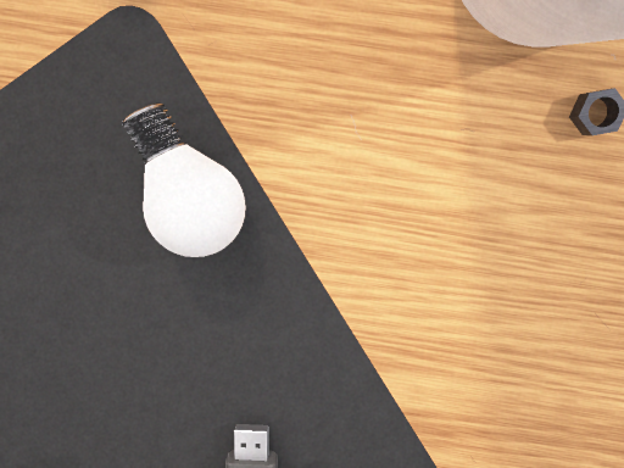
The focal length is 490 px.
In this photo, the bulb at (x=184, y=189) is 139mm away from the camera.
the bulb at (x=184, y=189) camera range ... 139mm.
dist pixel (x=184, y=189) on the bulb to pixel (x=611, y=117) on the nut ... 132mm.
